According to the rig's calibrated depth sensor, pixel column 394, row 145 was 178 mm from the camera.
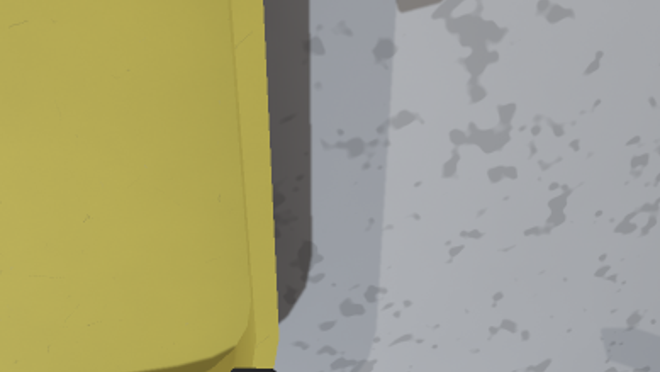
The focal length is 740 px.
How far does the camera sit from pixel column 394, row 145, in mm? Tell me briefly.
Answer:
Pixel column 394, row 145 has a depth from the camera of 178 mm.
